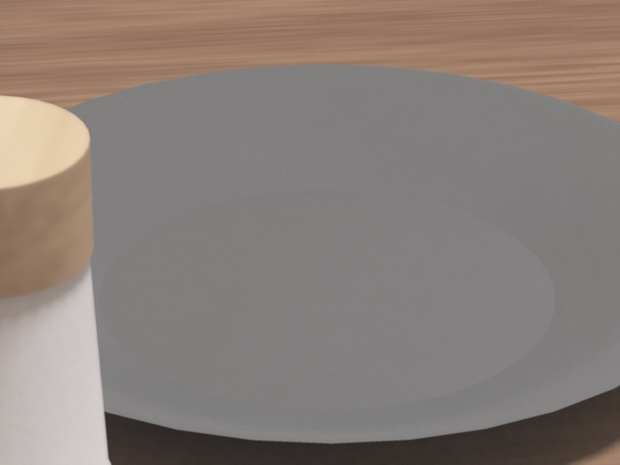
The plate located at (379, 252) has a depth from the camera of 88.2 centimeters.
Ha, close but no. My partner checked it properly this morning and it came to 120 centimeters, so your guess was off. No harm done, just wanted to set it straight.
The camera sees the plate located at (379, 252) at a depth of 120 centimeters.
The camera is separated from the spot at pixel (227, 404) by 109.3 centimeters.
